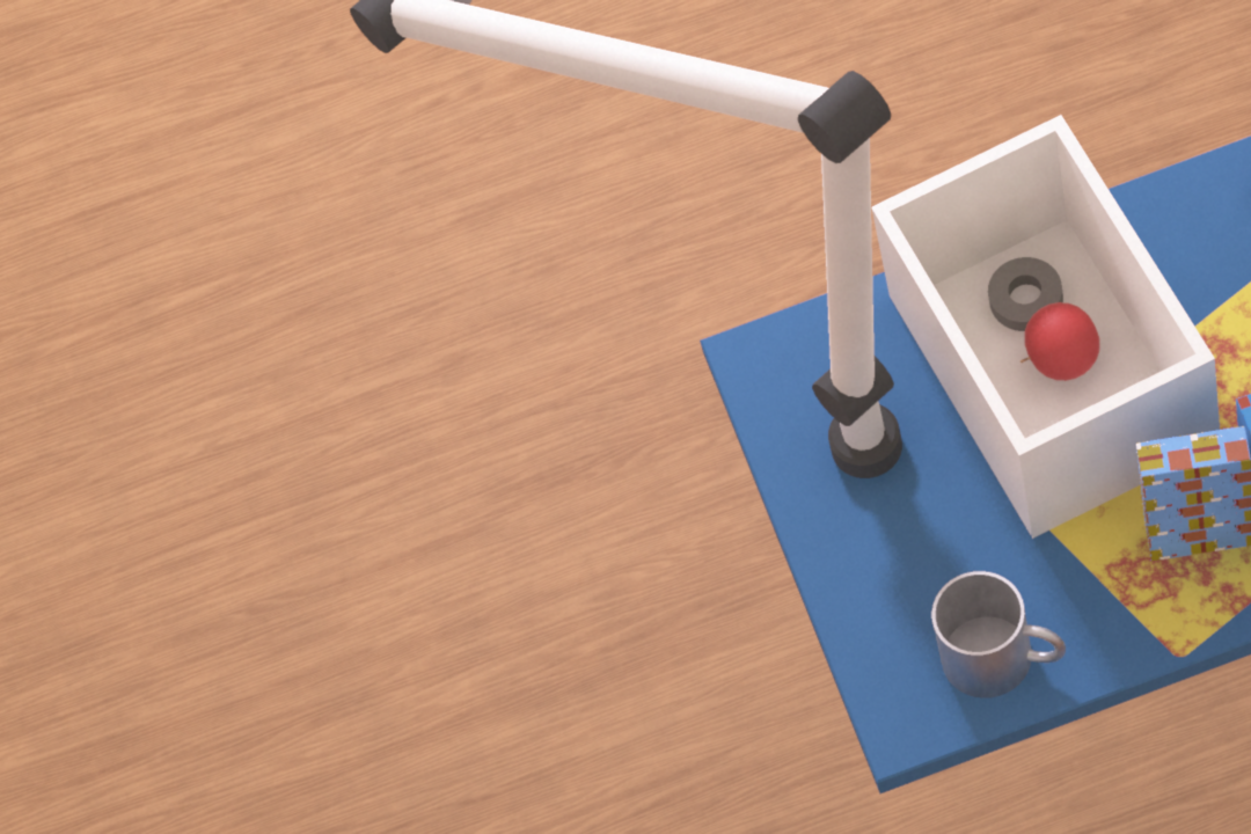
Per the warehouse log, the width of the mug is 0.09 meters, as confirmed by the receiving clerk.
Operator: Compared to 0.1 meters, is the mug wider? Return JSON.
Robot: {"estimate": false}
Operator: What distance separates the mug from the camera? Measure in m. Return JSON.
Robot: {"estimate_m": 3.34}
